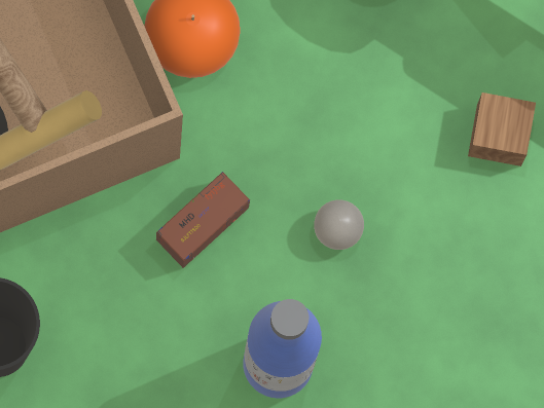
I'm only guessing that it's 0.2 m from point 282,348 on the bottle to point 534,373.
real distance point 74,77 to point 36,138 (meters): 0.11
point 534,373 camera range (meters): 3.21
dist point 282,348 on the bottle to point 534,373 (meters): 0.28
